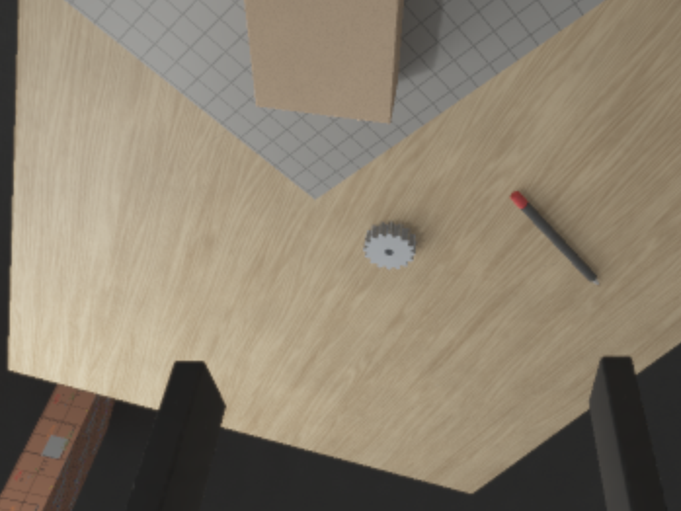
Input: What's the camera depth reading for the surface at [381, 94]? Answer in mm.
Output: The surface at [381, 94] sits about 424 mm away.
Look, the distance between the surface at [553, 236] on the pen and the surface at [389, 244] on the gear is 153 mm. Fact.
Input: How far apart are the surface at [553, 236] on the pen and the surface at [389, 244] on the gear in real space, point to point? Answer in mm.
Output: According to the information above, 153 mm.
